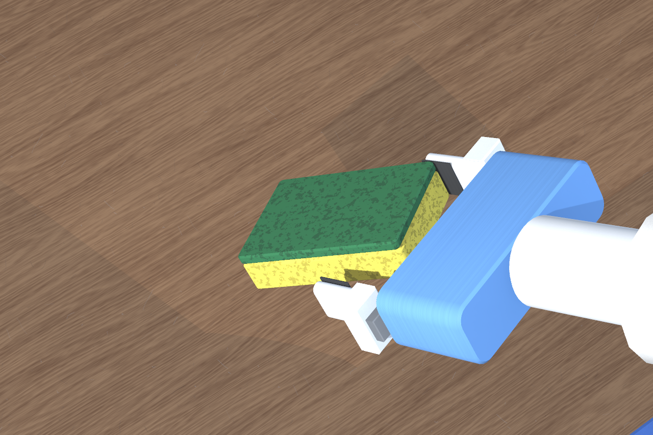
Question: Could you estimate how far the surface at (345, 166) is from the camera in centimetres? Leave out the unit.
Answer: 211.4

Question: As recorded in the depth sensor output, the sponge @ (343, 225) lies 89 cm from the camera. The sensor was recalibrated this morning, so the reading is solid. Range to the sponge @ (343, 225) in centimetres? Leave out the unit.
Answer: 89

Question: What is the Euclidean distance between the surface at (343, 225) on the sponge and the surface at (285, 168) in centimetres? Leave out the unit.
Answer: 121.1

